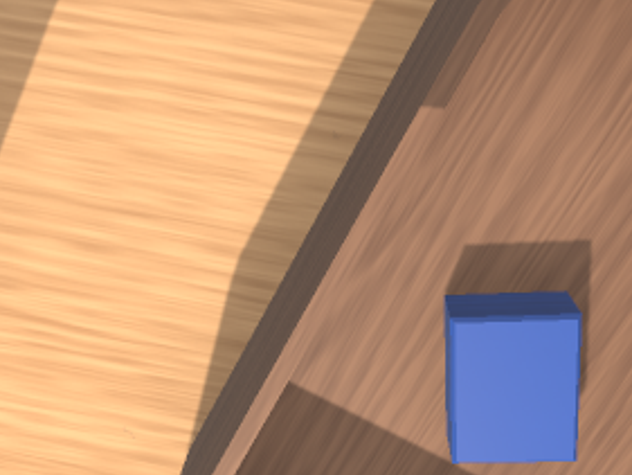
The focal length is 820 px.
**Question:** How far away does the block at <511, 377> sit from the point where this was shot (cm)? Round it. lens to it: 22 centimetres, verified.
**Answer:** 22

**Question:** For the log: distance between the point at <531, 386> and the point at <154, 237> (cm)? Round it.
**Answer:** 11

